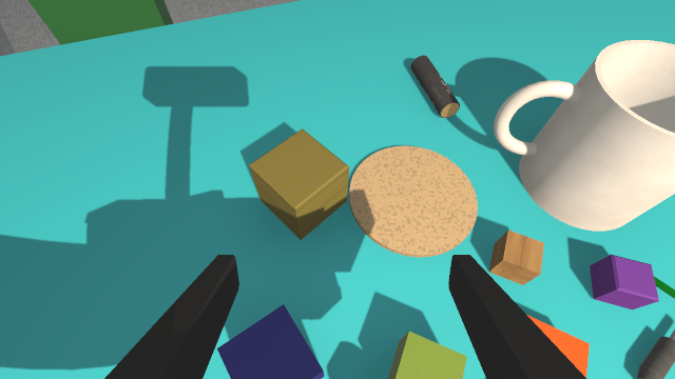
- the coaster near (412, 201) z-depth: 0.25m
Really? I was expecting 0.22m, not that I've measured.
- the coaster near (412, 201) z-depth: 0.25m
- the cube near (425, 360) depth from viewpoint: 0.17m
